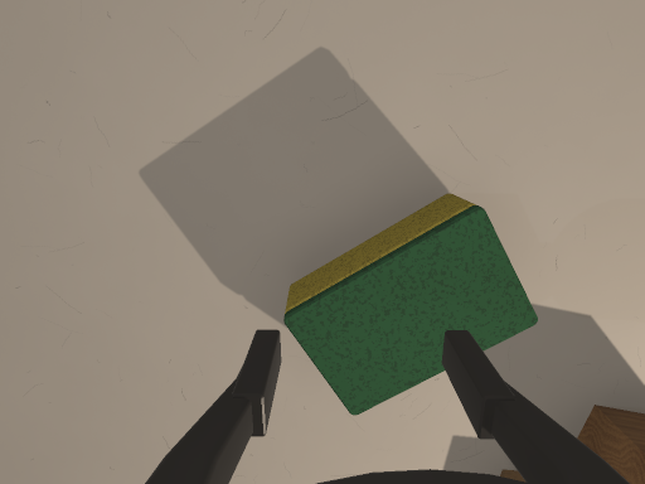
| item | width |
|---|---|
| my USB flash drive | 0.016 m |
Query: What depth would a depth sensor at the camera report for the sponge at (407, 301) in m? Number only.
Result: 0.17
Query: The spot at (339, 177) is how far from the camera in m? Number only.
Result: 0.193
